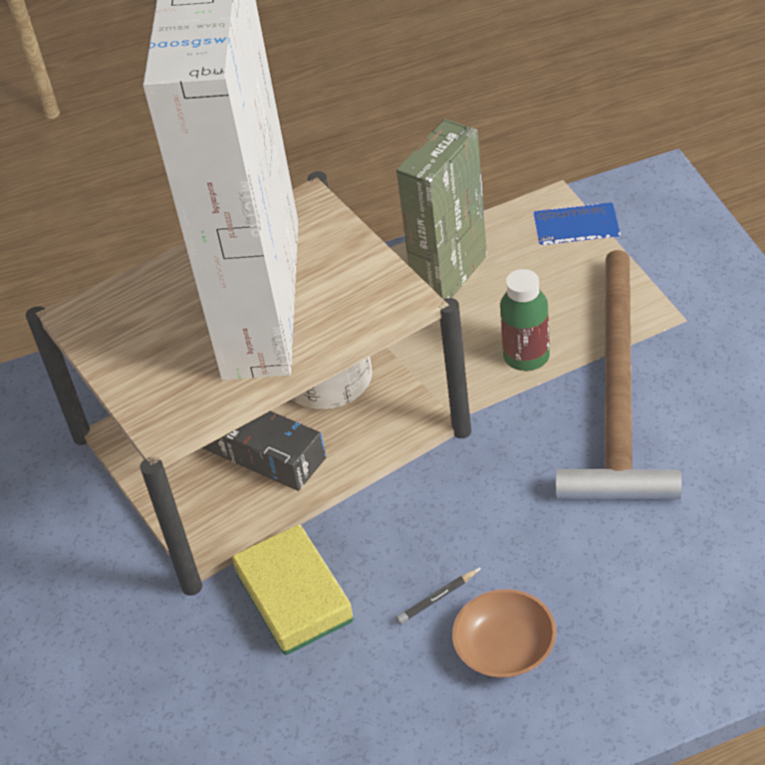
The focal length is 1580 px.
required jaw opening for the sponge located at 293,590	0.07 m.
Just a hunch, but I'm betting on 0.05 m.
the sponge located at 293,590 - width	0.07 m.
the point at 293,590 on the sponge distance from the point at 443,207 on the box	0.4 m.
